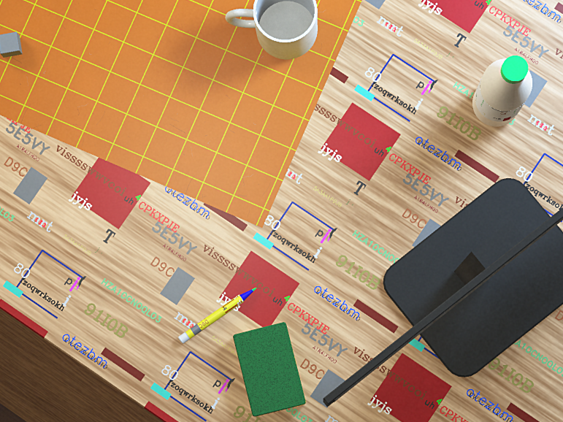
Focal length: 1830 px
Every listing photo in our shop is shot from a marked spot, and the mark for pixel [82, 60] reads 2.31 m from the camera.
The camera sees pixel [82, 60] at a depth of 2.31 m.
